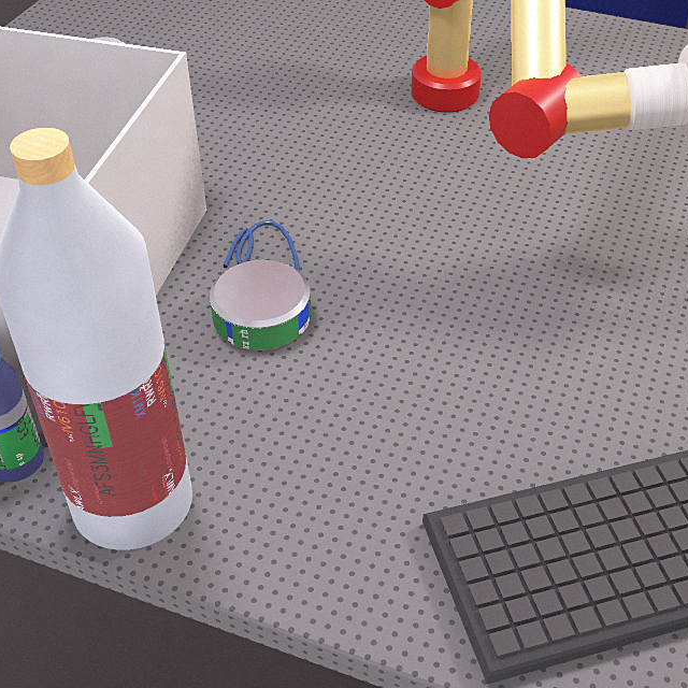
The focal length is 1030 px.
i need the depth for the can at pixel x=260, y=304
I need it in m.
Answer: About 0.86 m.
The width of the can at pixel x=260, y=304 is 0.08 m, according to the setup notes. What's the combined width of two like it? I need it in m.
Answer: That comes to 0.16 m.
